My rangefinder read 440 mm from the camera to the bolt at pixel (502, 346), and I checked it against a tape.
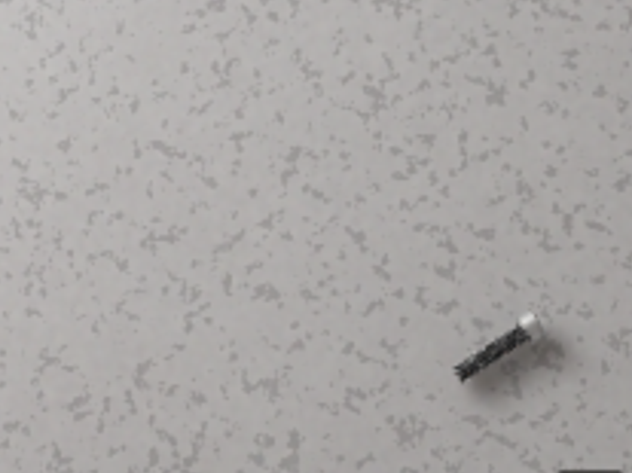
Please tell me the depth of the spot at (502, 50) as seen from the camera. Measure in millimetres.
About 470 mm.
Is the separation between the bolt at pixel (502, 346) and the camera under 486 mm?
Yes.
